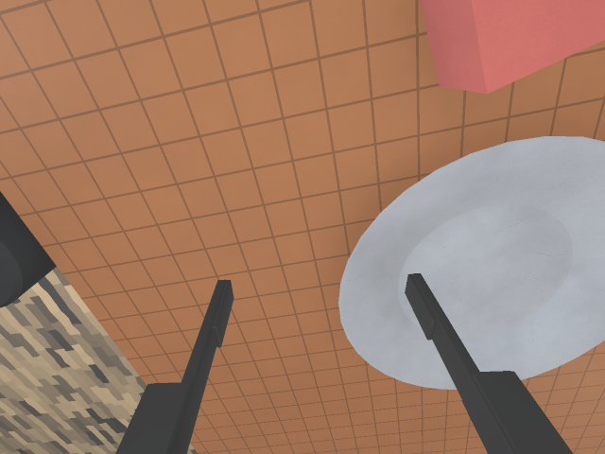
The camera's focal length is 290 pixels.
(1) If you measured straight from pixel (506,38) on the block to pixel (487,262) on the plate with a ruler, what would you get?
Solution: 152mm
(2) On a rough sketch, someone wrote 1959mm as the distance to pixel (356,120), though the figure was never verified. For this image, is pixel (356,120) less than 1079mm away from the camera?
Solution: yes
